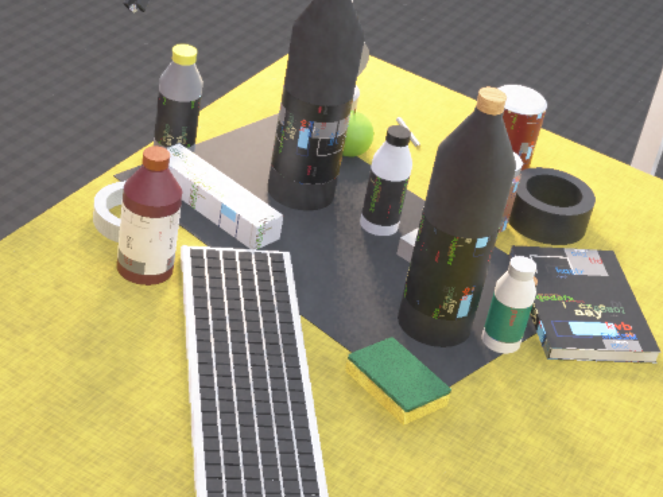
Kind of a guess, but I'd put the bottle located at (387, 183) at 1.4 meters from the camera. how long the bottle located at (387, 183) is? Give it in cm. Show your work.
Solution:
Distance from the camera ≈ 180.5 cm
Opposite edges: (376, 234), (400, 125)
Size in pixels = √((400 - 376)² + (234 - 125)²) = 112 px
Focal length ≈ 1460 px
Real size = distance from the camera · size in pixels / focal length = 180.5 · 112 / 1460 = 13.8 cm
